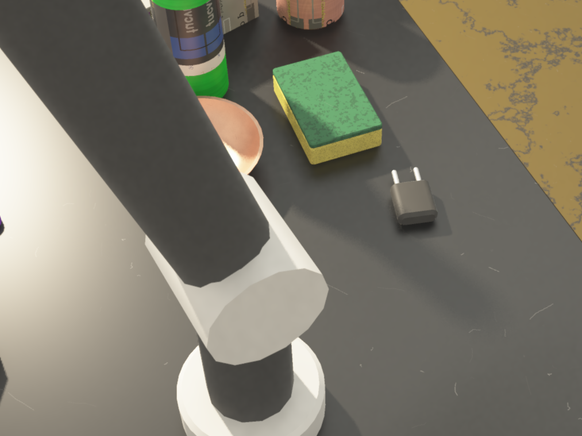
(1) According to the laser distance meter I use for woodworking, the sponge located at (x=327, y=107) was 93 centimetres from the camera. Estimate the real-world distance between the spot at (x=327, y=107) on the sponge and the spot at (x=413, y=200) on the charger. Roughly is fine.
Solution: 12 centimetres
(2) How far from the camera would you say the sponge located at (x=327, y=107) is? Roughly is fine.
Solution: 93 centimetres
